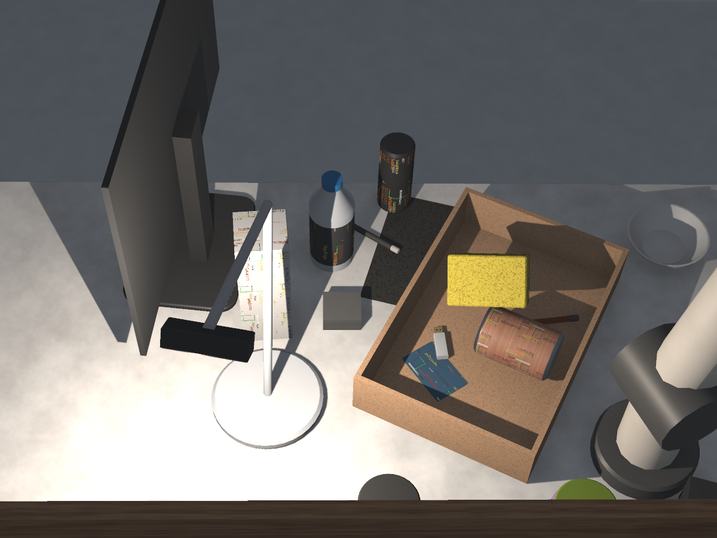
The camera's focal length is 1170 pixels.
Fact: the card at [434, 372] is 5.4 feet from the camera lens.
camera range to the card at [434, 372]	5.4 feet
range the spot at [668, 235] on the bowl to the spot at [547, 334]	1.1 feet
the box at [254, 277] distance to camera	5.1 feet
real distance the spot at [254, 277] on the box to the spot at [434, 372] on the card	1 foot
